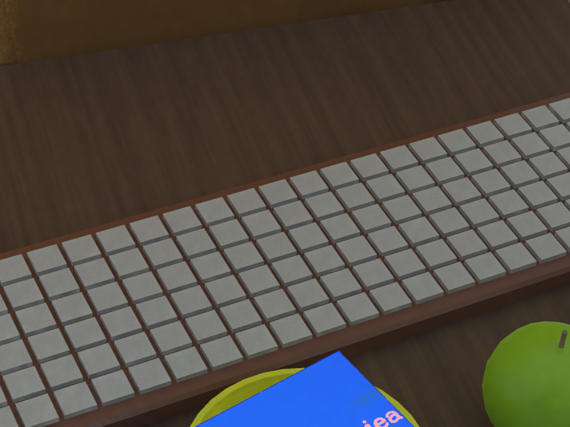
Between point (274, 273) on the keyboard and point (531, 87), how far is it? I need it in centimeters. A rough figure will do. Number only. 24
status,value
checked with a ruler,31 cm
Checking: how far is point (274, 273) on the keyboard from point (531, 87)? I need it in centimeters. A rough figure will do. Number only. 31
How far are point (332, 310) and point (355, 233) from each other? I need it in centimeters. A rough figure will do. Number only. 8
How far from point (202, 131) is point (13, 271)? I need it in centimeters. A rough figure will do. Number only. 21
